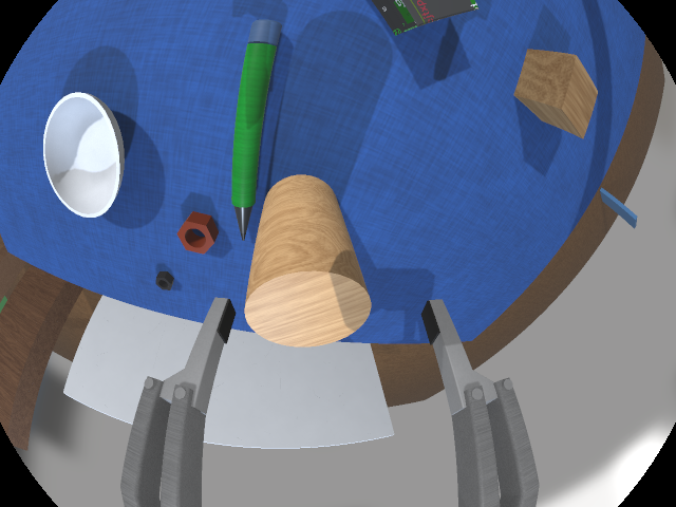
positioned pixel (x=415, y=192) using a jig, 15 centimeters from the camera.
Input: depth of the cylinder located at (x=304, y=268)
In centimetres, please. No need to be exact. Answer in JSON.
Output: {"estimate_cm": 7}
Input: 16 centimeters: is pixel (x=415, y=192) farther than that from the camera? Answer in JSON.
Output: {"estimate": false}
